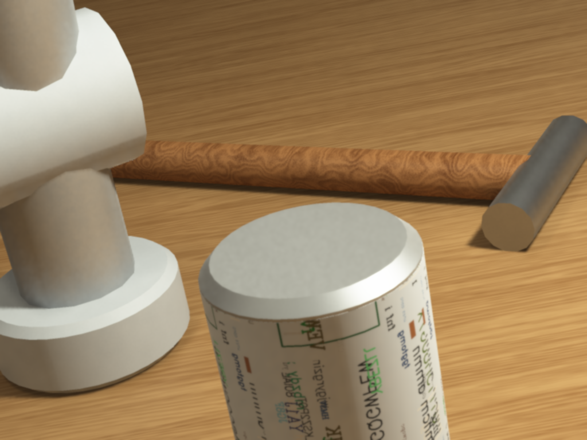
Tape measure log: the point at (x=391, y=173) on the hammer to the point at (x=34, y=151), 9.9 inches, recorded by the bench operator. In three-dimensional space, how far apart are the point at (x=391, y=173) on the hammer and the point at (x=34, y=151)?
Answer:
Straight line: 9.9 inches.
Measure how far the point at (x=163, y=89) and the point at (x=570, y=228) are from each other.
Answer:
It comes to 18.2 inches.
